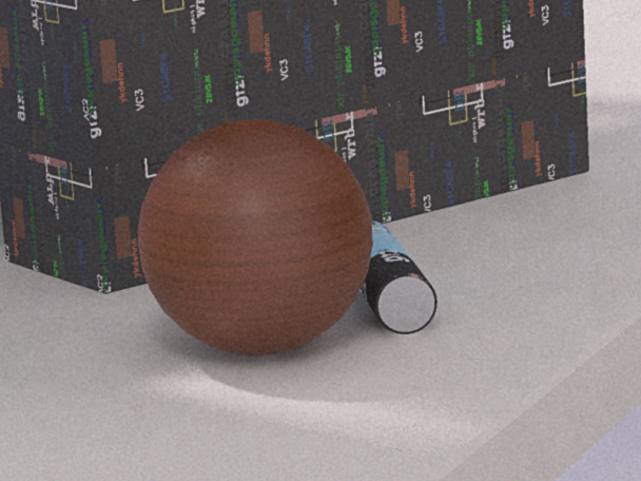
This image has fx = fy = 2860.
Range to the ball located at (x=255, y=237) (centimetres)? 78 cm
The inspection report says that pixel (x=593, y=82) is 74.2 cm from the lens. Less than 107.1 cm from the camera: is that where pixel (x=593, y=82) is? yes
